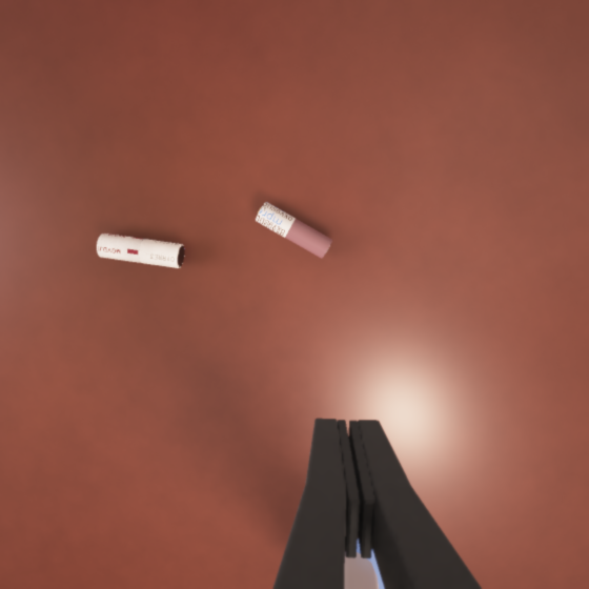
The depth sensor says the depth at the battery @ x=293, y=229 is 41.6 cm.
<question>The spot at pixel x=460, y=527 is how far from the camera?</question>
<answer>Approx. 49.4 cm.</answer>
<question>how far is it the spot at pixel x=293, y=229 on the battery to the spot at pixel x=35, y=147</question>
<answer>Approx. 26.2 cm.</answer>
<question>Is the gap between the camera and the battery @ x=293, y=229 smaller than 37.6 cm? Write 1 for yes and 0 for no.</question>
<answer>0</answer>
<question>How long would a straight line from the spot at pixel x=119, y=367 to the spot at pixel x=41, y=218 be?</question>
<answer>Approx. 16.9 cm.</answer>
